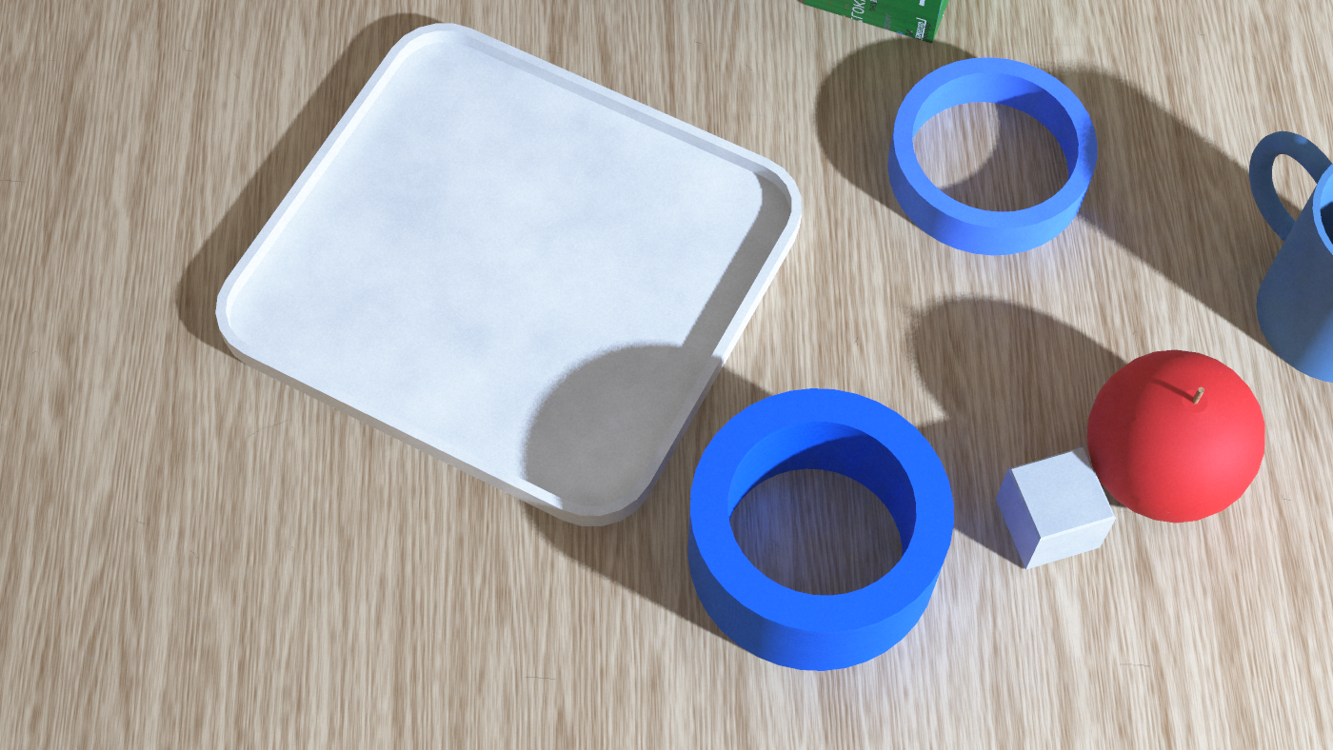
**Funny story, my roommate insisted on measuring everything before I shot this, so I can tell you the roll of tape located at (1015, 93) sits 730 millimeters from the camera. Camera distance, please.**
730 millimeters

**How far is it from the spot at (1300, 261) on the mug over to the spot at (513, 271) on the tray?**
about 268 millimeters

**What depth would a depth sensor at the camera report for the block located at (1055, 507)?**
about 636 millimeters

